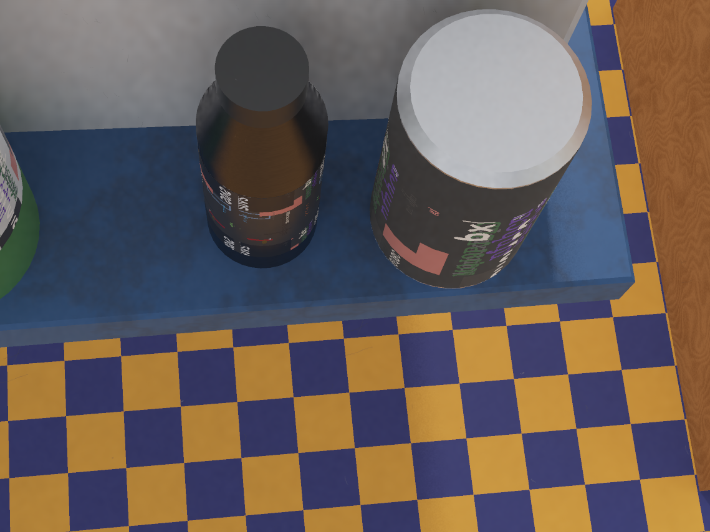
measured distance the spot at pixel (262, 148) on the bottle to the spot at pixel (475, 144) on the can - 2.8 in.
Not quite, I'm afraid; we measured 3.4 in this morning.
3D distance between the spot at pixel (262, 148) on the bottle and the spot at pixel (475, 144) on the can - 3.4 in.
